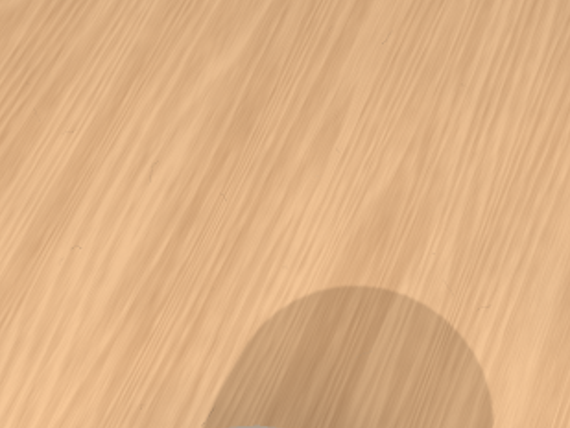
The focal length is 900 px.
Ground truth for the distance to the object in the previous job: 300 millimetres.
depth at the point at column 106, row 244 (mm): 296
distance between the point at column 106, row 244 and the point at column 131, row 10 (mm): 91
